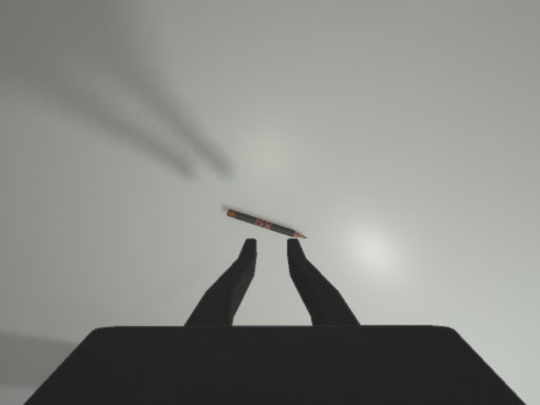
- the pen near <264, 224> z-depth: 207 mm.
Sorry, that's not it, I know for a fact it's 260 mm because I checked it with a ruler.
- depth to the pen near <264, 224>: 260 mm.
